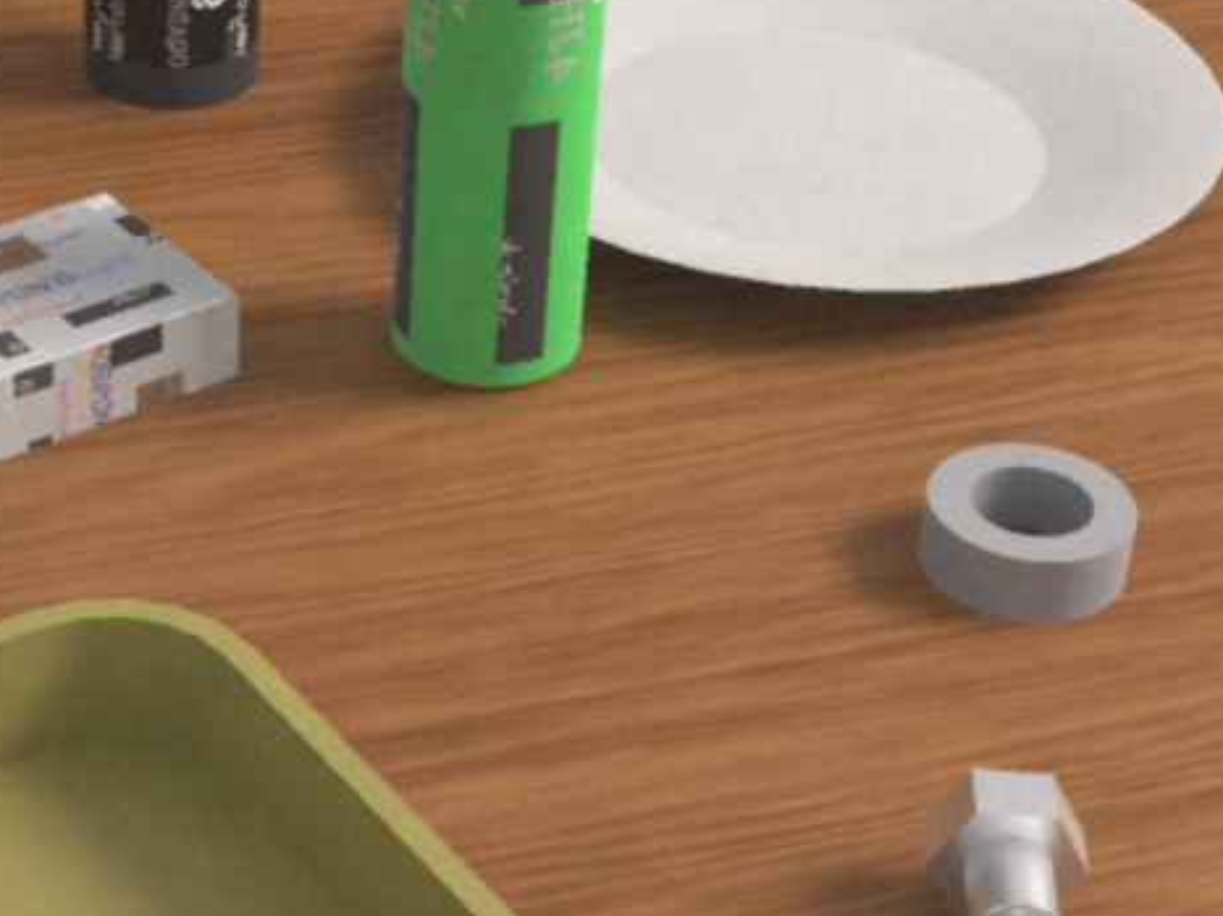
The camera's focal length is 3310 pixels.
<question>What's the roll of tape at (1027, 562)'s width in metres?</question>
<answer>0.051 metres</answer>
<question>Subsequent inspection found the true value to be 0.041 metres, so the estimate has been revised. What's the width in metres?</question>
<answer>0.041 metres</answer>
